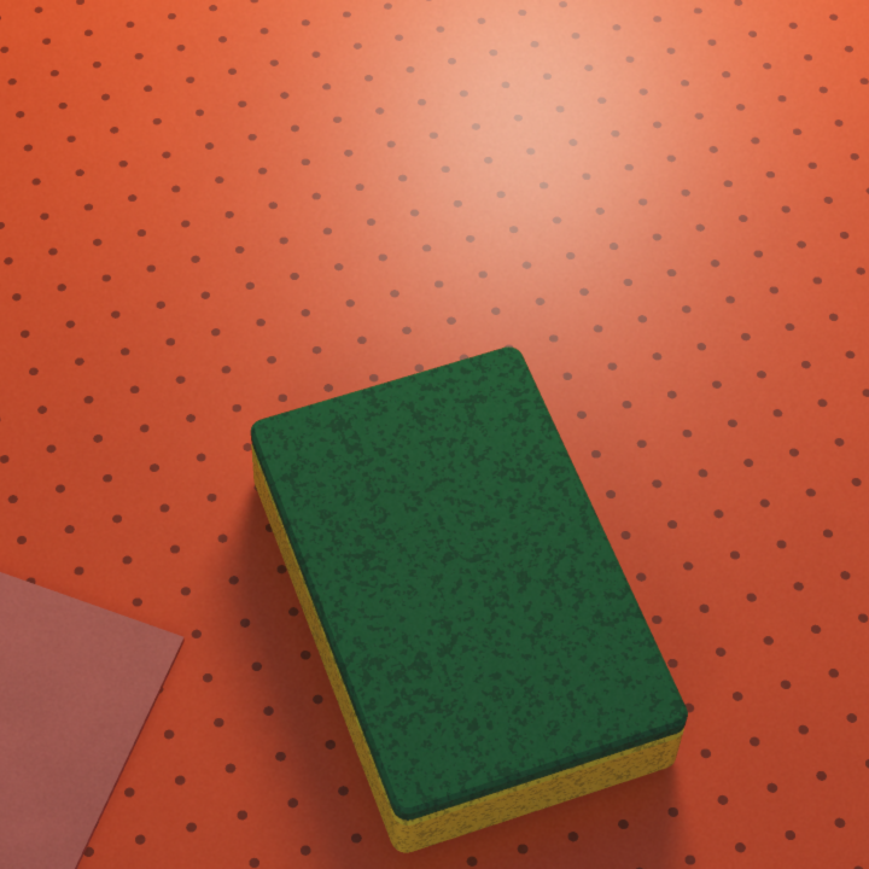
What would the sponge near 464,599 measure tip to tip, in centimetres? 11.2 cm.
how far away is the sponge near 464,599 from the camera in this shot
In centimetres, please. 56.7 cm.
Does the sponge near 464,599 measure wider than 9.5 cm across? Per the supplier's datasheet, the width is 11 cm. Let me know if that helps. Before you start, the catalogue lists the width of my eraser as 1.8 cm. Yes.
